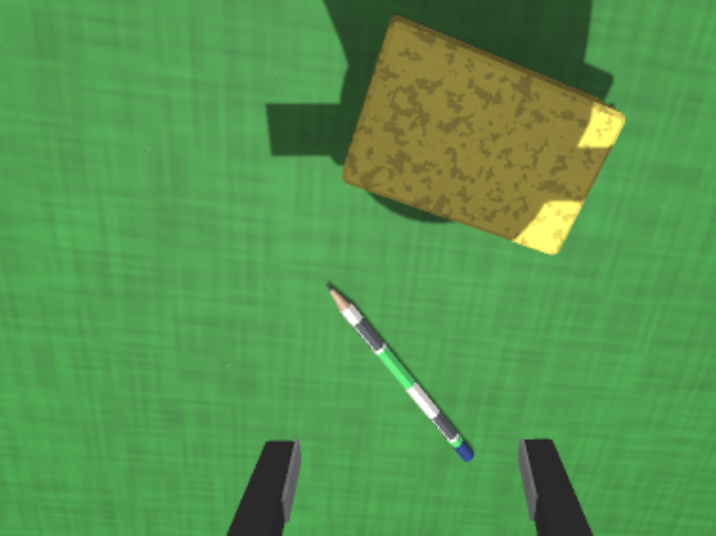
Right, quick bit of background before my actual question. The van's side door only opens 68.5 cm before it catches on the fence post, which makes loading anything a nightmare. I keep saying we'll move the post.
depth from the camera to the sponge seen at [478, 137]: 22.8 cm
